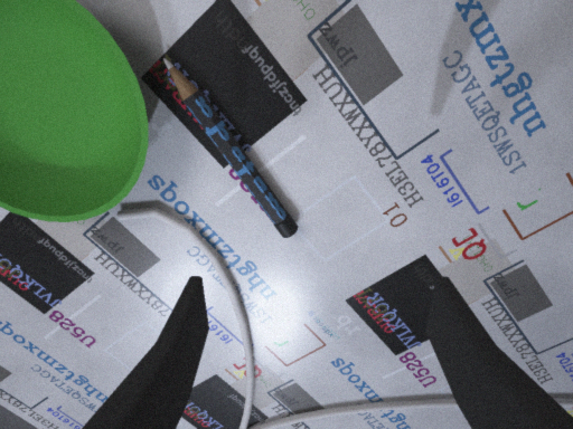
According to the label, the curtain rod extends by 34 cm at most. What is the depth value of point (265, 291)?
21.1 cm.
